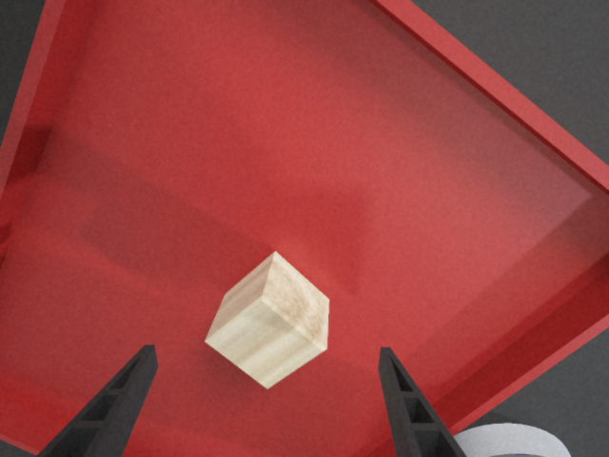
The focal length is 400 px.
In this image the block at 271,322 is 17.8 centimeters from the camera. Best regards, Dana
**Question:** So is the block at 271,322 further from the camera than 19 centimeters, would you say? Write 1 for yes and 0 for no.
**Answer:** 0

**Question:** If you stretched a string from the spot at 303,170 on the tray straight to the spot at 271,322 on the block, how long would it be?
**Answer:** 7.2 centimeters

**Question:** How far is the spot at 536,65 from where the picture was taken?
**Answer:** 16.4 centimeters

